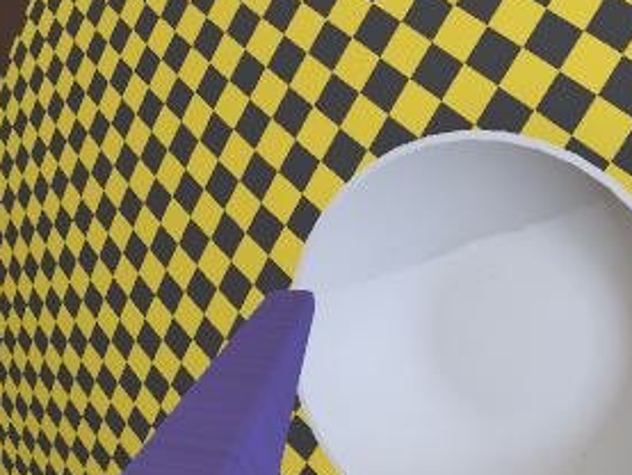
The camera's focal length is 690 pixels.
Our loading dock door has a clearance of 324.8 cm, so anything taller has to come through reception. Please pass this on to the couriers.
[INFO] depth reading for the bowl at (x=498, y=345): 24.6 cm
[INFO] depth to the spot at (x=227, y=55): 32.4 cm
